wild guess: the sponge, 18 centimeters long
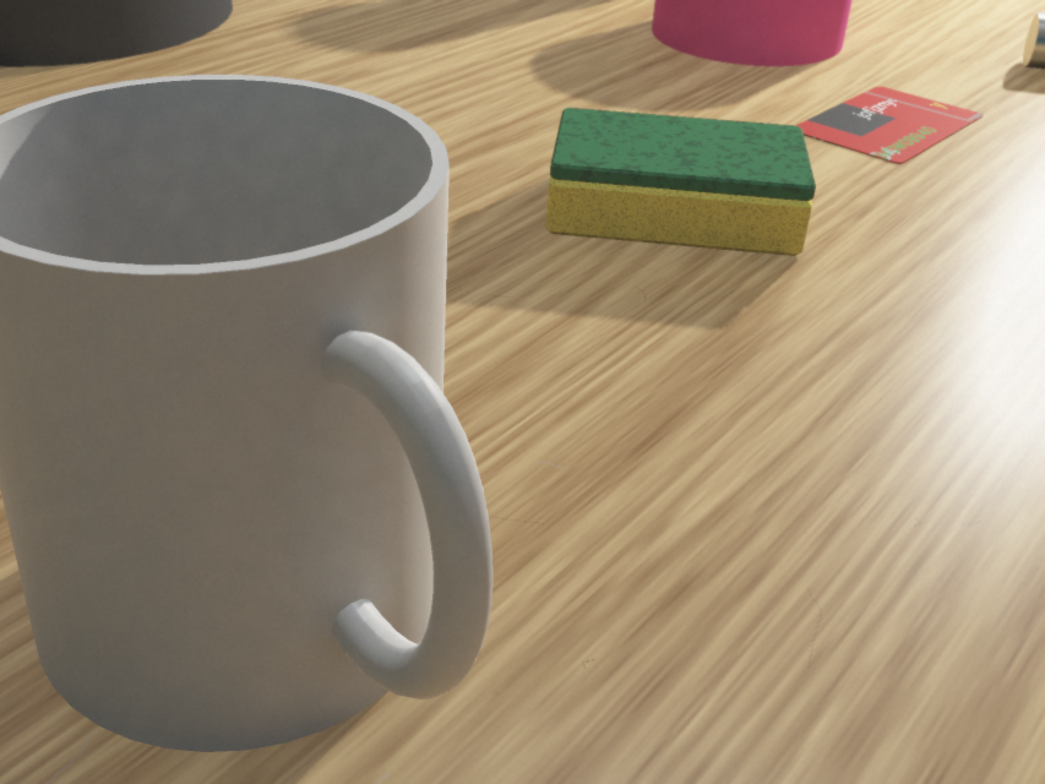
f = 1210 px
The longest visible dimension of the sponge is 9 centimeters.
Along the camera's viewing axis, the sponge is 42 centimeters out.
